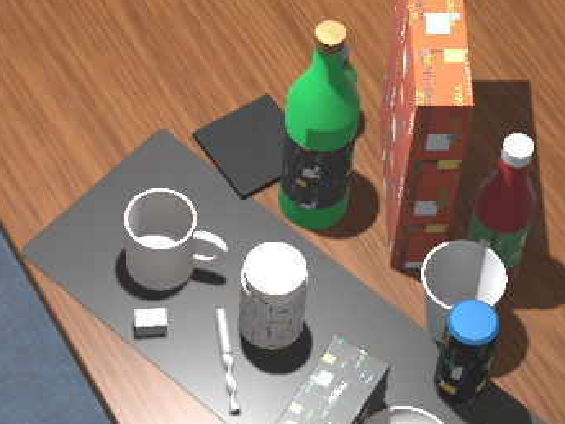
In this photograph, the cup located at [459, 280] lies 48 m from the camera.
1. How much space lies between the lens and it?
Roughly 2.3 m. The 48 m figure must have the wrong number or unit.
